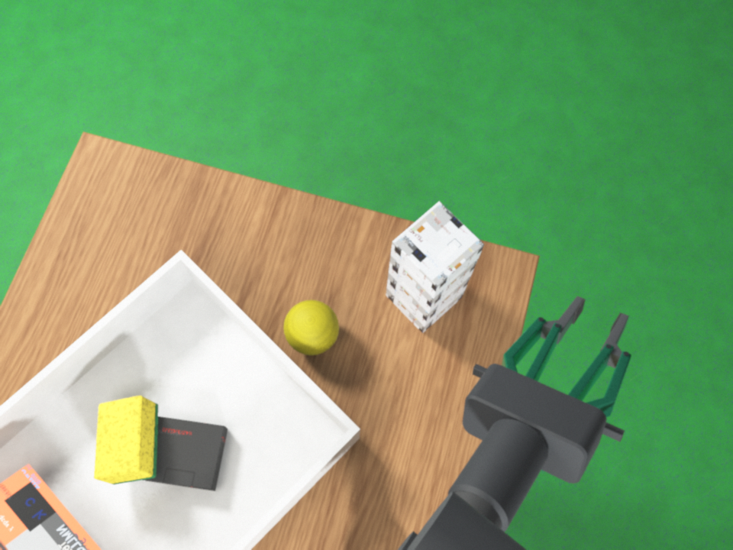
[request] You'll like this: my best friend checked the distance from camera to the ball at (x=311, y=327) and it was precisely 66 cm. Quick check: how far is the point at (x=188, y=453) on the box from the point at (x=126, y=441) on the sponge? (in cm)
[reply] 5.5 cm
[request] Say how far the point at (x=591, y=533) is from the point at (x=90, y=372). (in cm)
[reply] 77.4 cm
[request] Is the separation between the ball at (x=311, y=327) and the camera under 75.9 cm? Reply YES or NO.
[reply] YES
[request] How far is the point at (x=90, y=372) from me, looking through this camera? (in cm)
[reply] 69.2 cm
